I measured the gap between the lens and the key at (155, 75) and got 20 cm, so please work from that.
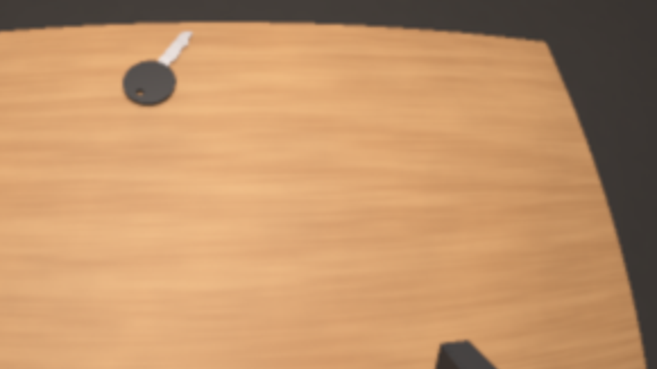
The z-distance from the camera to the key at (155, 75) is 20 cm.
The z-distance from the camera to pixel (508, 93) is 24.2 cm.
